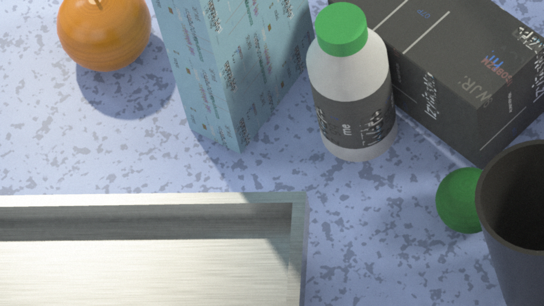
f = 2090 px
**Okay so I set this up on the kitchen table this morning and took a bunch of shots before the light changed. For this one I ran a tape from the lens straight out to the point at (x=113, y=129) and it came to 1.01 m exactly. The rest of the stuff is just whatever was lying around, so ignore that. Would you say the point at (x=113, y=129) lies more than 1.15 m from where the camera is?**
no

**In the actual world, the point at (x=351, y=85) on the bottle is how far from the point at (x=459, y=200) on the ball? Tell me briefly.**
Straight line: 0.07 m.

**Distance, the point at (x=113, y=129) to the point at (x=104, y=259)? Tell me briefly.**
I get 0.07 m.

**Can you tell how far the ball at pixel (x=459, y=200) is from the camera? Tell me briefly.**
Depth: 0.93 m.

